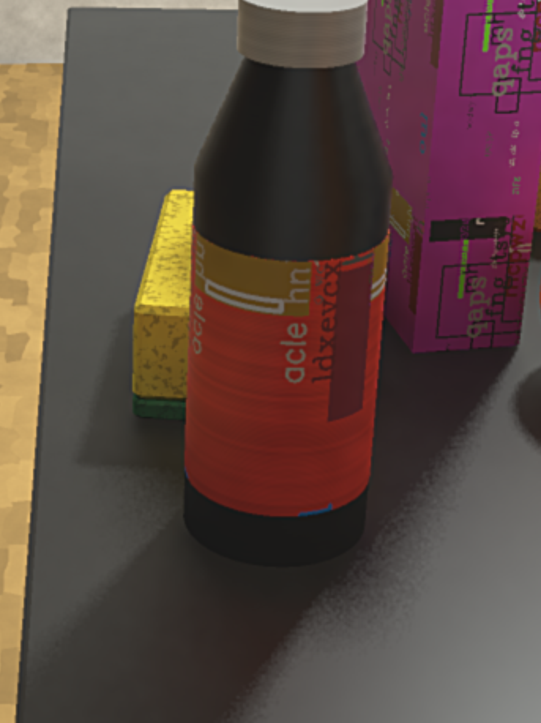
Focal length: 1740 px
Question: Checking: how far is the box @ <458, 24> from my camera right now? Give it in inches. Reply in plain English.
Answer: The z-distance from the camera to the box @ <458, 24> is 20 inches.

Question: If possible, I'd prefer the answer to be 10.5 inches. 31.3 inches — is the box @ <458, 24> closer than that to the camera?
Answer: Yes.

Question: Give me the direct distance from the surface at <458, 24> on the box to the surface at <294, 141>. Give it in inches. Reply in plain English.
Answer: Taking depth into account, the surface at <458, 24> on the box and the surface at <294, 141> are 5.2 inches apart.

